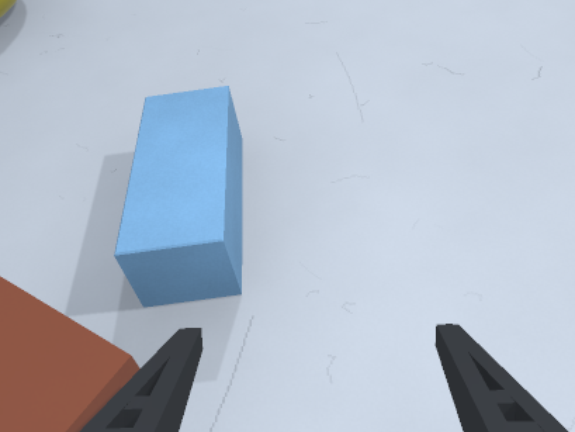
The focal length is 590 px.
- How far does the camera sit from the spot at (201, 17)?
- 27.3 cm
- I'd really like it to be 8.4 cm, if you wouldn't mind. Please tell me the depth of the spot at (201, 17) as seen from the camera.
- 27.3 cm
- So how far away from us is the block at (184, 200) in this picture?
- 15.9 cm
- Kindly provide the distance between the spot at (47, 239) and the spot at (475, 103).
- 15.1 cm
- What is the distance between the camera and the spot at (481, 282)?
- 15.7 cm
